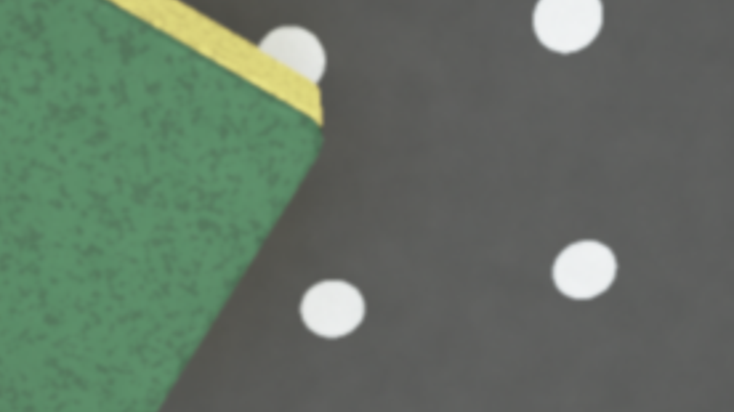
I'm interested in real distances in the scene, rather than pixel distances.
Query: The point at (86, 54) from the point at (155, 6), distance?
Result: Around 1.8 cm.
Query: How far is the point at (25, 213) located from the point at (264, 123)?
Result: Around 3.8 cm.
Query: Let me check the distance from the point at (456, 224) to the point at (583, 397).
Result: Around 4.6 cm.
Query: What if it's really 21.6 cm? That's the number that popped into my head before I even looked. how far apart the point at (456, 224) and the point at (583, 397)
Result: Around 4.6 cm.
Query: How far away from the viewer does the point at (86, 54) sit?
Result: Around 14.1 cm.
